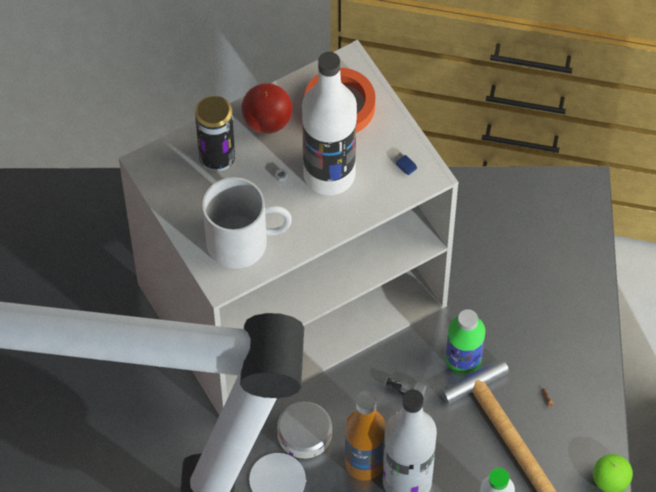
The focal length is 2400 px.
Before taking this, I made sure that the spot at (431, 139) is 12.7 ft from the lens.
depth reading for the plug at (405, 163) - 9.4 ft
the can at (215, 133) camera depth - 9.1 ft
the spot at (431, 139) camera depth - 12.7 ft
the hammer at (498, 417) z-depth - 10 ft
